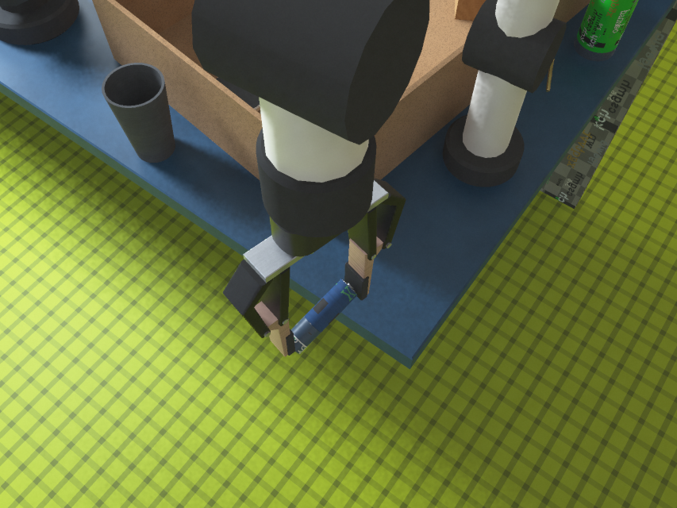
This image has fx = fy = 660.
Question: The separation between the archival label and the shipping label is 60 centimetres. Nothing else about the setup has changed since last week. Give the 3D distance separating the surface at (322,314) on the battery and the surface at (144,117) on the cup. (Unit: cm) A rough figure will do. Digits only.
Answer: 37

